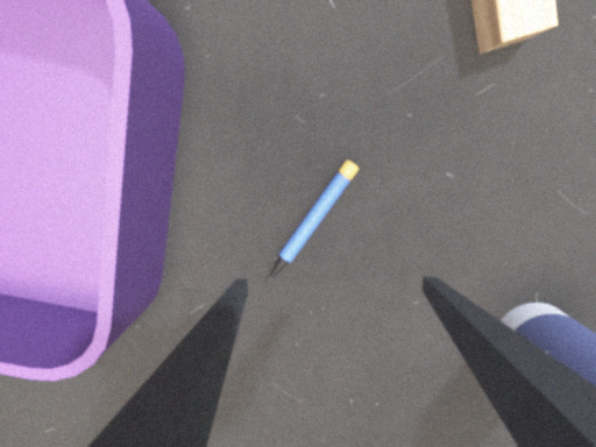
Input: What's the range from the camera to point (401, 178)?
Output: About 21.3 cm
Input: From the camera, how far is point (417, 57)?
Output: About 19.7 cm
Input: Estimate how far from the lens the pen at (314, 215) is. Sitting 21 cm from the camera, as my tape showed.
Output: 21 cm
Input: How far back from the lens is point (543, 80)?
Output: About 19.8 cm
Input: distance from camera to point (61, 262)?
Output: About 22.8 cm
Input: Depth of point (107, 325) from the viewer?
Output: About 17 cm
